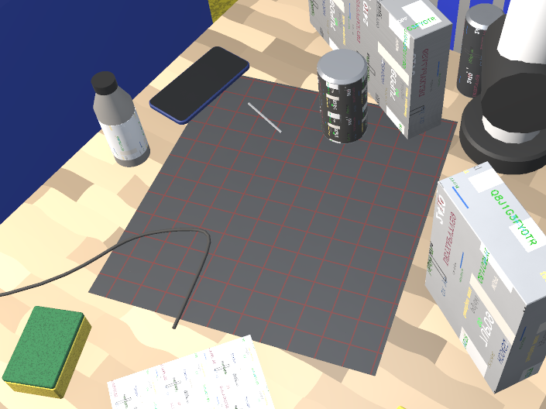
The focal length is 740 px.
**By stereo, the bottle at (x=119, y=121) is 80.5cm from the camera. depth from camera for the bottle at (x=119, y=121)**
80.5cm

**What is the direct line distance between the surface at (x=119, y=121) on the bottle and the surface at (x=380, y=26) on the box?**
30.1cm

